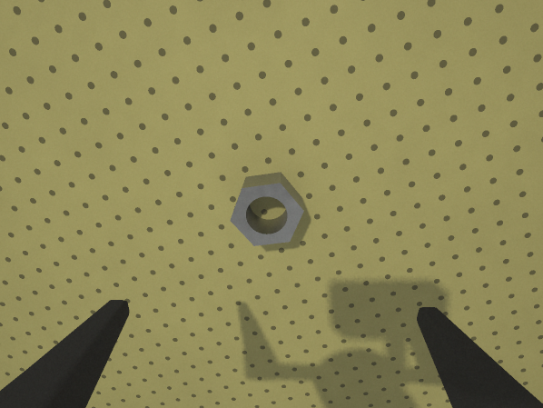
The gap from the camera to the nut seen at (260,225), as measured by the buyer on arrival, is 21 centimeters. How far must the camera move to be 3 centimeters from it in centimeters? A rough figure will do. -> 18 centimeters
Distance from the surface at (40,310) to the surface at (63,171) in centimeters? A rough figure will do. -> ~12 centimeters
